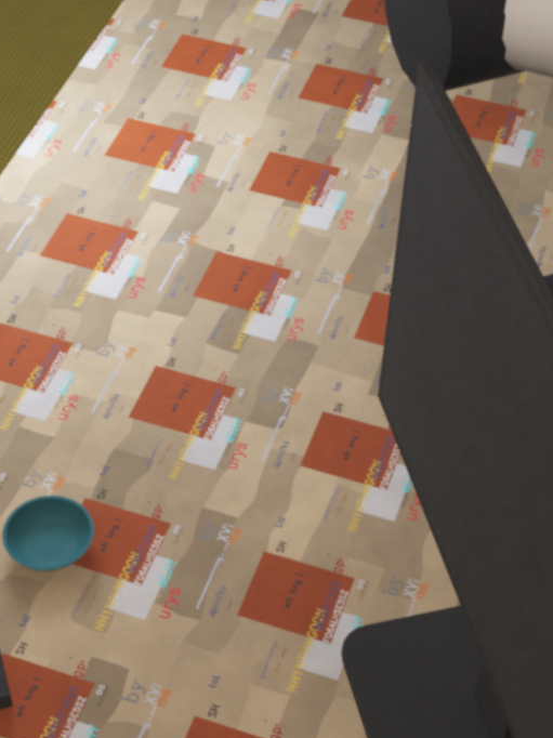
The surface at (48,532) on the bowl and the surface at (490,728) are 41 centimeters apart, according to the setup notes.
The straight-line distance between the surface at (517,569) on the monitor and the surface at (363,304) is 53 centimeters.
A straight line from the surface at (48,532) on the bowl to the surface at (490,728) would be 41 centimeters long.
